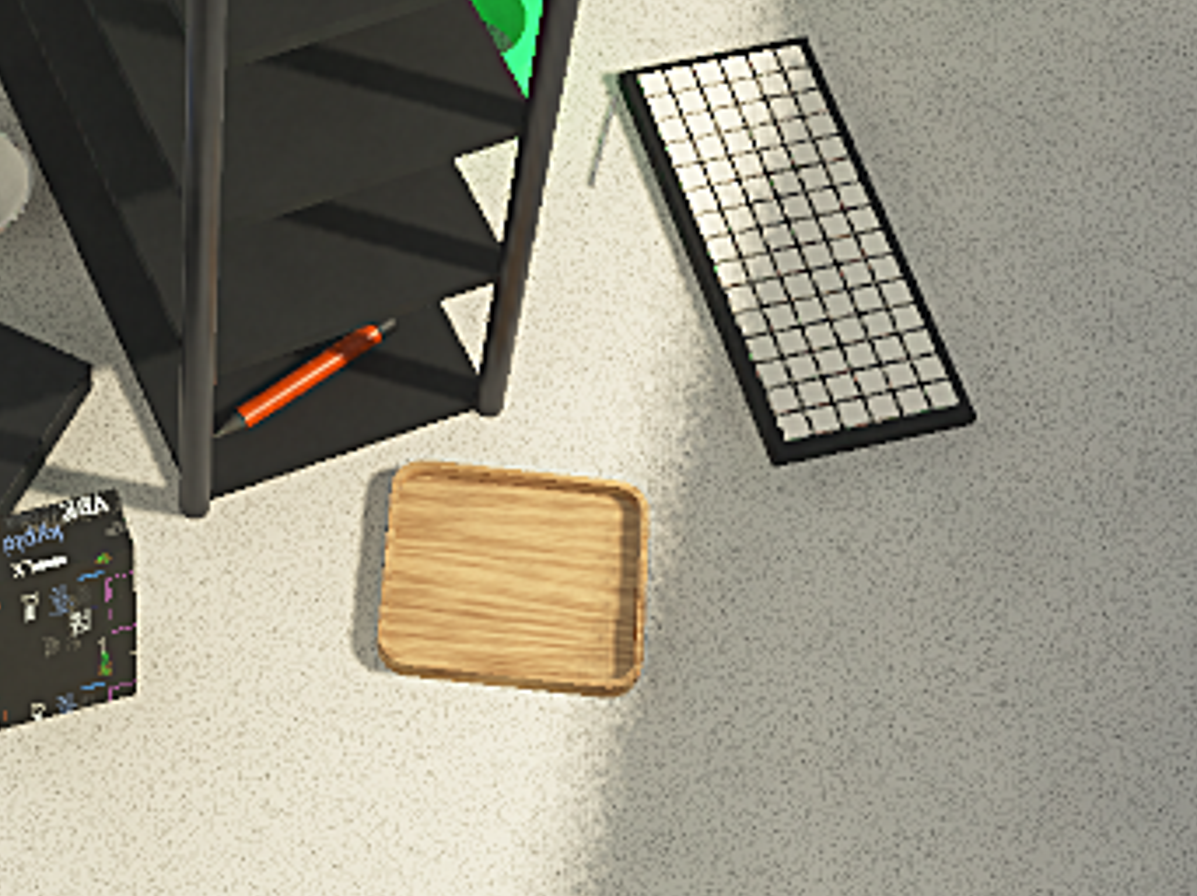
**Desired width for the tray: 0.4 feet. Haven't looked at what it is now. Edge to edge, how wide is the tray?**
Approximately 0.5 feet

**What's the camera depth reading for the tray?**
Approximately 5.9 feet

